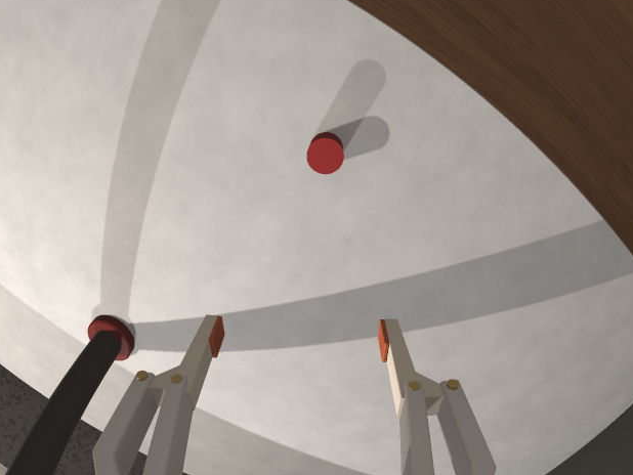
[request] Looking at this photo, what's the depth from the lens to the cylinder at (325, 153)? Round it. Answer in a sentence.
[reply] The cylinder at (325, 153) sits about 0.4m away.
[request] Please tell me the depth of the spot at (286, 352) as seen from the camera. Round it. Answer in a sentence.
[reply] Its depth is about 0.57m.
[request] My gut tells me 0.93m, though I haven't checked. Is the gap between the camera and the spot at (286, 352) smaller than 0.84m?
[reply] Yes.
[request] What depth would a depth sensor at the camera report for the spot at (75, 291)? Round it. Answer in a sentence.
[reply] That's 0.55m.
